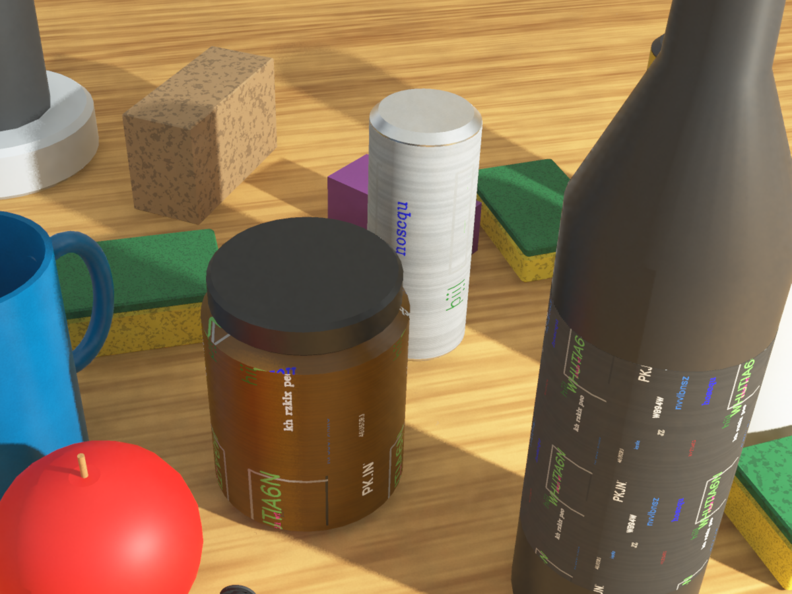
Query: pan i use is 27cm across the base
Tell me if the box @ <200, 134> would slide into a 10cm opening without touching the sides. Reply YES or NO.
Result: YES
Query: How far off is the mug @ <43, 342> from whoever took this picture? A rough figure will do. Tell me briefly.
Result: The range from the camera to the mug @ <43, 342> is 45cm.
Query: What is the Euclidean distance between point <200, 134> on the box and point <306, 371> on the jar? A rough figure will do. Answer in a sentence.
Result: In the real scene, point <200, 134> on the box and point <306, 371> on the jar are separated by 27cm, point to point.
